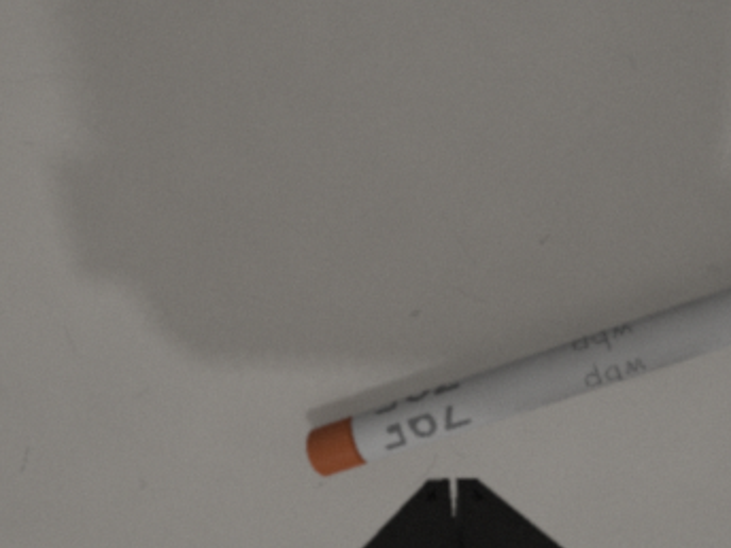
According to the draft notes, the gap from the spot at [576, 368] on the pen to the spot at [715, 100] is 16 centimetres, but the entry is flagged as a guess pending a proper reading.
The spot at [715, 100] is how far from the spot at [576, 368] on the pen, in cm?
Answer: They're about 5.2 centimetres apart.
